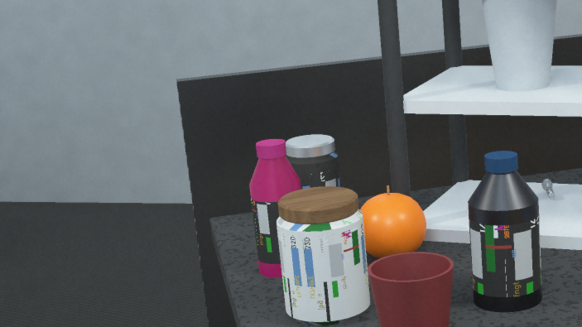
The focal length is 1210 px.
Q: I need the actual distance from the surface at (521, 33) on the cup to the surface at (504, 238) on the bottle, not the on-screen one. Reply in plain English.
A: That's roughly 272 millimeters.
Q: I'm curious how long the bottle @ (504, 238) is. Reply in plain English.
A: Somewhere around 147 millimeters.
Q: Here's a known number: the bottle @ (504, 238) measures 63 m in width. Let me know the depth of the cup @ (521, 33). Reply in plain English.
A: Maybe 1258 millimeters.
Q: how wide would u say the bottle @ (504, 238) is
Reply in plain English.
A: It looks closer to 63 millimeters, so I'd double-check that 63 m.
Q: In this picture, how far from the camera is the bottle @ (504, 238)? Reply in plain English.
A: 1093 millimeters, roughly.
